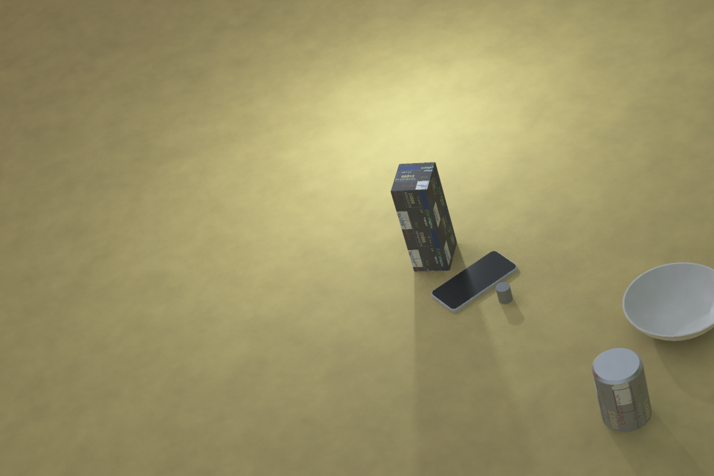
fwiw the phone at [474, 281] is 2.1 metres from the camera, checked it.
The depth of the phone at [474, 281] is 2.1 metres.
